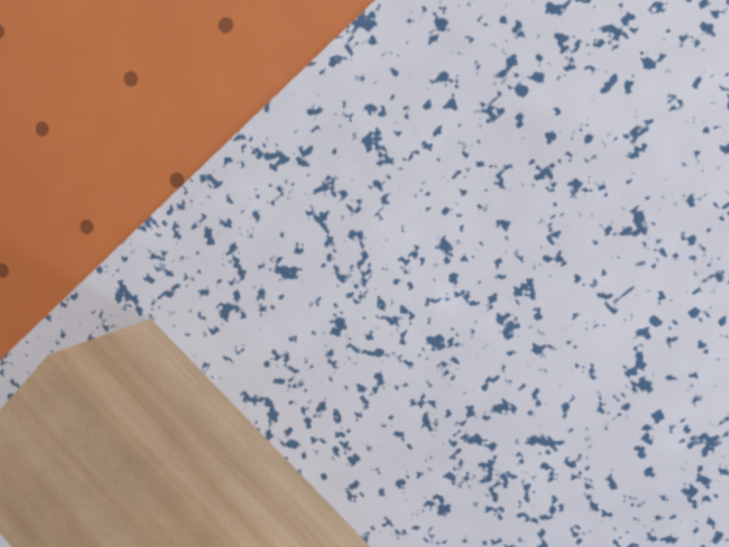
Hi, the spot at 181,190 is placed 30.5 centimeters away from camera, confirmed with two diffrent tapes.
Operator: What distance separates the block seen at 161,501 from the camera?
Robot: ~23.7 centimeters
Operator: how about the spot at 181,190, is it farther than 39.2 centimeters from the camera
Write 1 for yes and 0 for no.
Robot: 0
